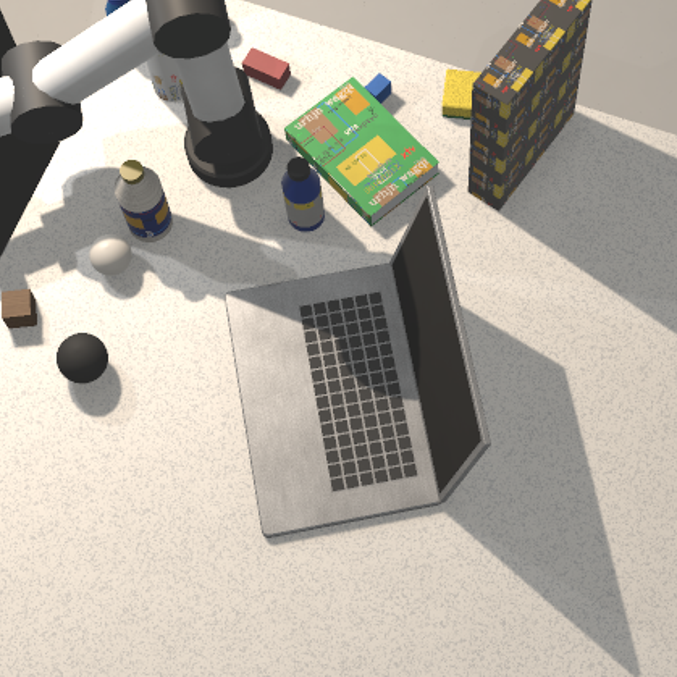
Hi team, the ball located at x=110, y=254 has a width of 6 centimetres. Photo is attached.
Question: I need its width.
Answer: 6 centimetres

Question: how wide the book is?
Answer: 21 centimetres

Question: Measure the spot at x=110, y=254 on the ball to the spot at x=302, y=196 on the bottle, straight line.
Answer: 29 centimetres

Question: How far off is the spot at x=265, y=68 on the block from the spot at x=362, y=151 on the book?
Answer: 21 centimetres

